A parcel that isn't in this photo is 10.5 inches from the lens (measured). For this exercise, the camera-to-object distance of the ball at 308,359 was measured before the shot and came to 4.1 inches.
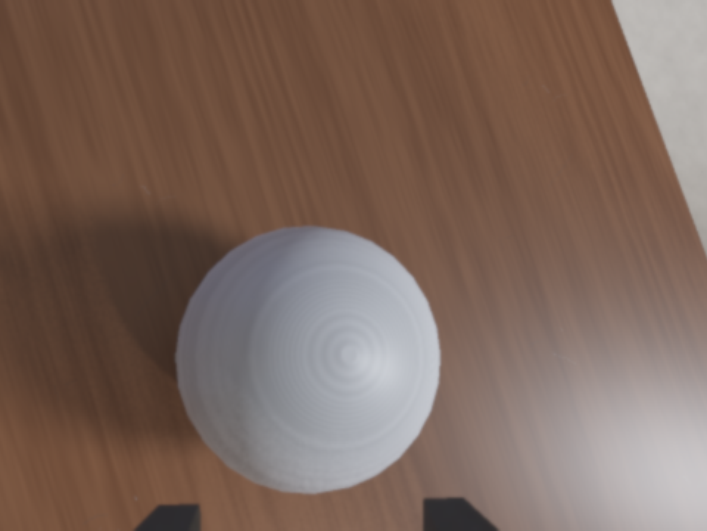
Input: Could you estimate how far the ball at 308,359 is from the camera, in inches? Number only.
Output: 4.1
